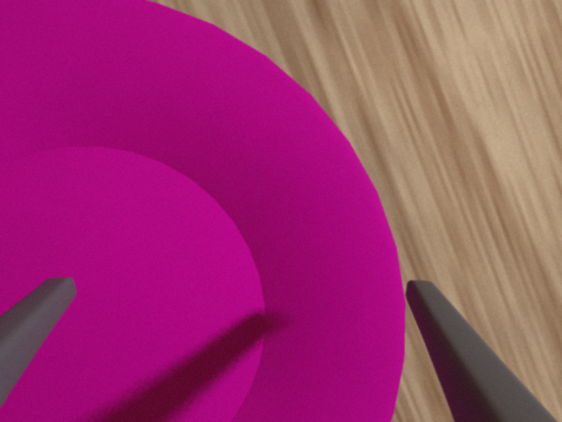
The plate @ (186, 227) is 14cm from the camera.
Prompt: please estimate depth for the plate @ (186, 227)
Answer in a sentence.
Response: The camera depth at the plate @ (186, 227) is 14cm.

